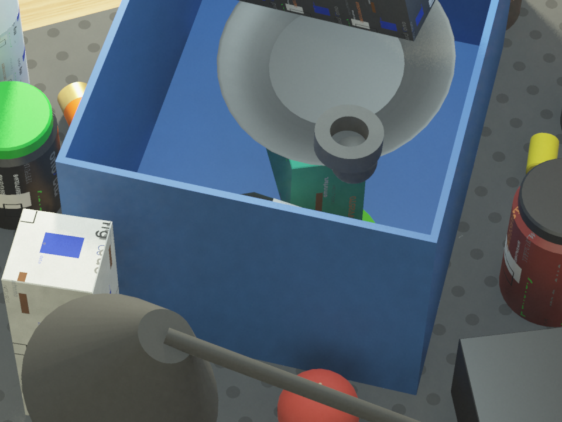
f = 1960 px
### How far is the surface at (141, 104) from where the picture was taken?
1.73 meters

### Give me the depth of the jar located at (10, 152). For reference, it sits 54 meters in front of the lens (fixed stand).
Roughly 1.65 meters. The 54 meters figure must have the wrong number or unit.

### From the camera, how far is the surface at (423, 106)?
1.67 meters

